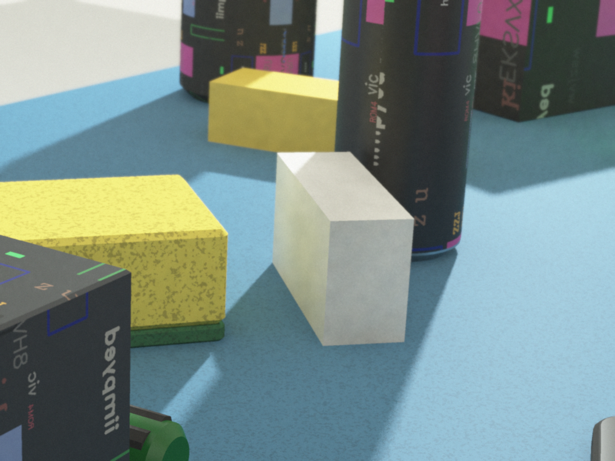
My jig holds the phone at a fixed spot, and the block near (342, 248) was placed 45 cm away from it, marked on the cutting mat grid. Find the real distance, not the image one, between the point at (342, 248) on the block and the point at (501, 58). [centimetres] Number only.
34.5

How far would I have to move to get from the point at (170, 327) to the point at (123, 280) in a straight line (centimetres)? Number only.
15.2

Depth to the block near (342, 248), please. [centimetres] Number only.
45

